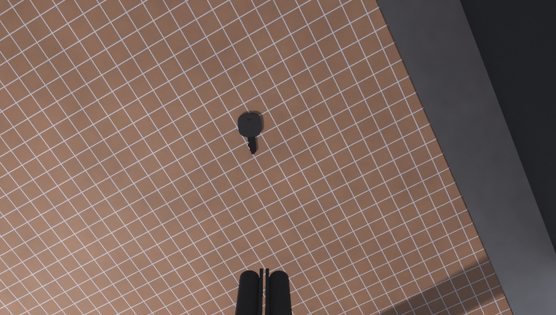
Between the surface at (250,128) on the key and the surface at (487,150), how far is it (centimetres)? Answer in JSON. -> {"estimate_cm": 88.3}
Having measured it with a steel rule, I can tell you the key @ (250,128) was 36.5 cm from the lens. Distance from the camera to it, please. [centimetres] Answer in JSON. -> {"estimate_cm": 36.5}
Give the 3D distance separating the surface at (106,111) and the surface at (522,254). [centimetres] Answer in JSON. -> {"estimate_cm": 112.2}
